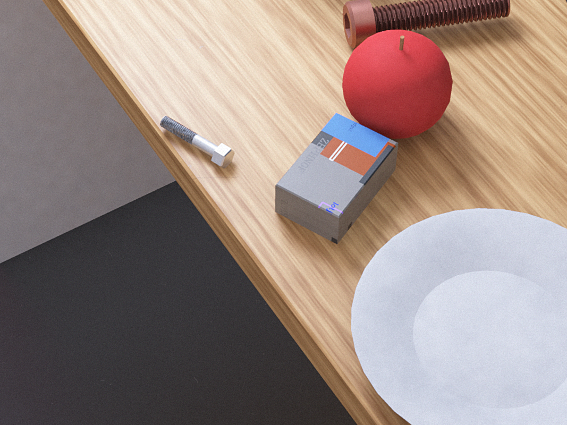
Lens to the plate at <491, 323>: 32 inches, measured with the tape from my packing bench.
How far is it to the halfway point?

16 inches.

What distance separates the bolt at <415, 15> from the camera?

Around 36.9 inches.

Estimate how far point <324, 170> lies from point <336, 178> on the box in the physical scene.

Around 0.3 inches.

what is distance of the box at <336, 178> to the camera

Around 33.3 inches.

